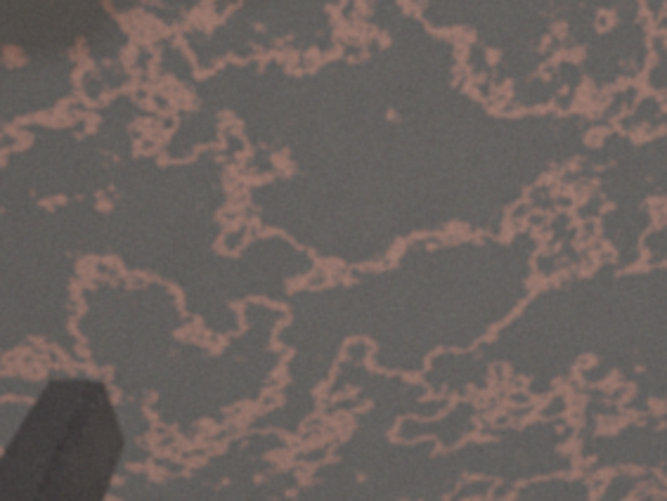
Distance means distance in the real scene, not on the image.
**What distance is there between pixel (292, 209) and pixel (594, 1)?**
158 mm.

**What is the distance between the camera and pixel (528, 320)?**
406 mm.

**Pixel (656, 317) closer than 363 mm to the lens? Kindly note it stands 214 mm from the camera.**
Yes.

